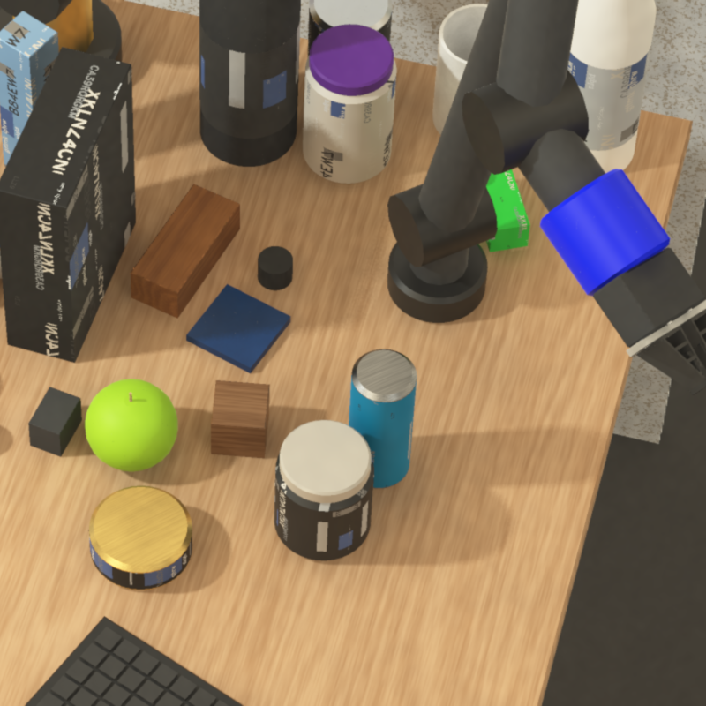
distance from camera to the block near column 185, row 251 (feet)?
Roughly 9.8ft.
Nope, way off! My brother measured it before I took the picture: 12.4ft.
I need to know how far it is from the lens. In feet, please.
It's 12.4ft away.
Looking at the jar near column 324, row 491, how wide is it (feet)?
0.3ft wide.
